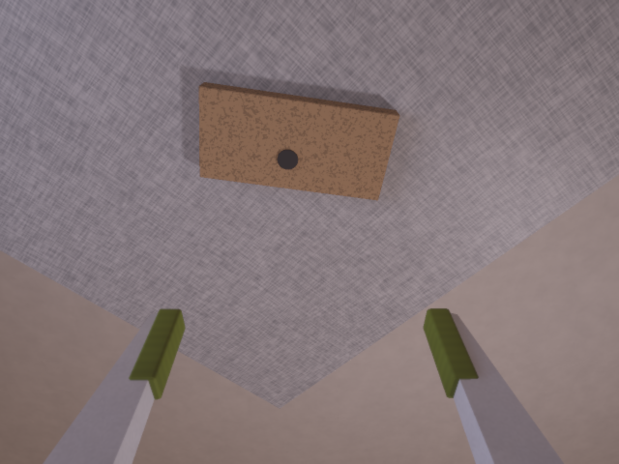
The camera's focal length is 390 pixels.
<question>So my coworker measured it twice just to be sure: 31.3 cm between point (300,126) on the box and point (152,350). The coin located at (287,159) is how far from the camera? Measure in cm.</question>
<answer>40.2 cm</answer>
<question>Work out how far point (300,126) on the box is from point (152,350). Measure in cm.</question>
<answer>31.3 cm</answer>
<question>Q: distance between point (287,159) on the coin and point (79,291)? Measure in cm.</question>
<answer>34.9 cm</answer>
